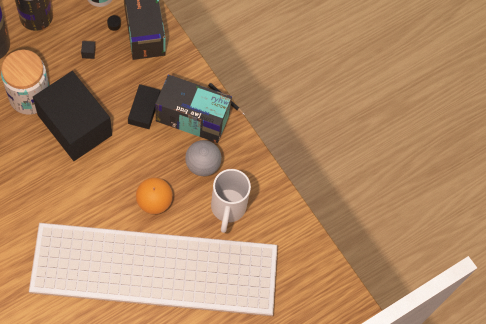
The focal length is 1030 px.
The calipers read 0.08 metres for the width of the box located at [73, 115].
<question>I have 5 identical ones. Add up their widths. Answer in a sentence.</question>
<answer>Going by the figure you gave, it's 0.4 metres.</answer>
